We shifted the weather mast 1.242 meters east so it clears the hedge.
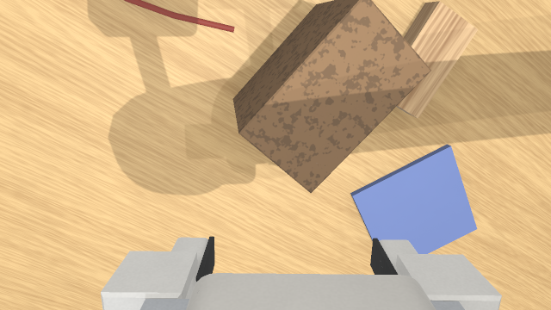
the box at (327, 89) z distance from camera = 0.165 meters
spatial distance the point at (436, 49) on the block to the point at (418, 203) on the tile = 0.12 meters
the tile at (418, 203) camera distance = 0.29 meters
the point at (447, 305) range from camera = 0.101 meters
